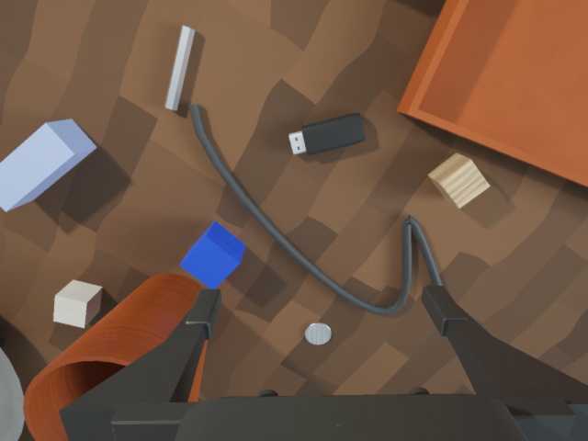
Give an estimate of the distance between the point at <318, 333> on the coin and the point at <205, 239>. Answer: 0.128m
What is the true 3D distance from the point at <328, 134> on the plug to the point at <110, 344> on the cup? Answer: 0.177m
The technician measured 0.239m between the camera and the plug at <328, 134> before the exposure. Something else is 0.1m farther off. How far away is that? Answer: 0.339m
